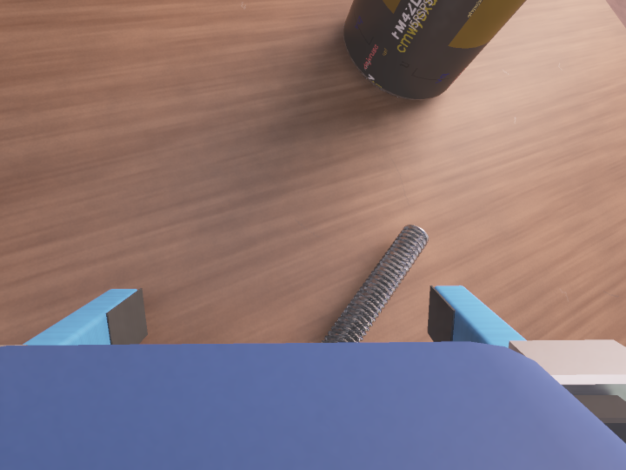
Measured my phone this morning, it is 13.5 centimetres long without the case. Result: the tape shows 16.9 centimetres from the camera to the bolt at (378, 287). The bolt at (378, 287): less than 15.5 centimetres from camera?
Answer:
no
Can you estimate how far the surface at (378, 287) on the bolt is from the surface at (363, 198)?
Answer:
The vector from the surface at (378, 287) on the bolt to the surface at (363, 198) has a length of 5.9 centimetres.
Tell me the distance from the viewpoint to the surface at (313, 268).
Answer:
The surface at (313, 268) sits 18.3 centimetres from the camera.
